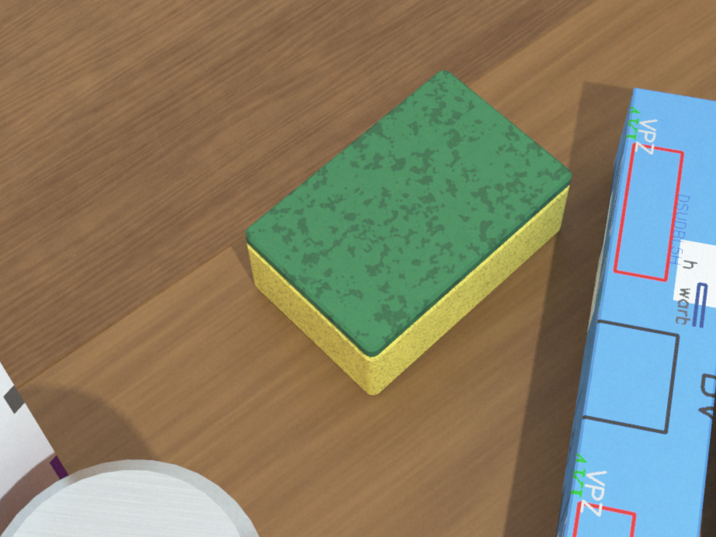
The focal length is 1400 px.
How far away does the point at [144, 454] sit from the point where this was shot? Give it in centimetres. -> 45.3 cm
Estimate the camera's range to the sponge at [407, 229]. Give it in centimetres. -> 44.7 cm
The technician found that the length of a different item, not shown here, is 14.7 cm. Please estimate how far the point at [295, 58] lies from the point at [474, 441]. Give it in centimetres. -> 110.8 cm
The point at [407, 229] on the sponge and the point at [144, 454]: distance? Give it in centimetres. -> 11.2 cm
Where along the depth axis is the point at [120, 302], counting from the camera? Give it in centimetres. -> 138.6 cm
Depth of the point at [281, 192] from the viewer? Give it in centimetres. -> 144.1 cm
